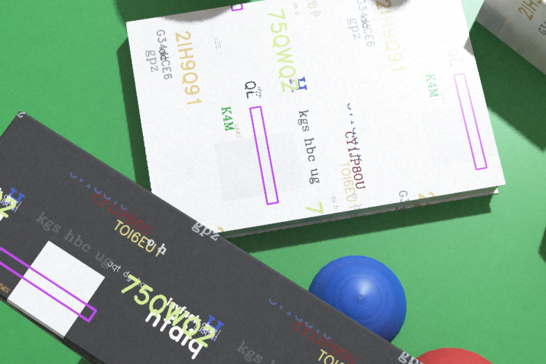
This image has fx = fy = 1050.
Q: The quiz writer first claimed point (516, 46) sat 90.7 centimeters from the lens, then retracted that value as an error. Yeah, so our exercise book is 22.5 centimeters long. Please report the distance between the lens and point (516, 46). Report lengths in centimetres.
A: 66.3 centimeters.
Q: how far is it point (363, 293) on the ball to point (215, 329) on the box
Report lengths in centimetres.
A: 26.8 centimeters.
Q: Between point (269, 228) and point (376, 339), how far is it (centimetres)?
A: 32.6 centimeters.
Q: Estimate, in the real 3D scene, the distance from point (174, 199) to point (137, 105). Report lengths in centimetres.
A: 7.4 centimeters.
